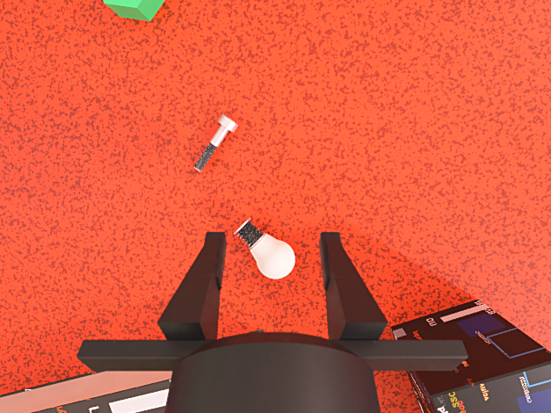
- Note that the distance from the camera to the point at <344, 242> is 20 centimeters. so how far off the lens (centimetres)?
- It's 20 centimetres away.
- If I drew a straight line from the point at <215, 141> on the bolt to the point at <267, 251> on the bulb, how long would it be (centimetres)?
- 7 centimetres
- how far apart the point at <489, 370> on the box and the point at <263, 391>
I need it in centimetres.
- Straight line: 12.3 centimetres.
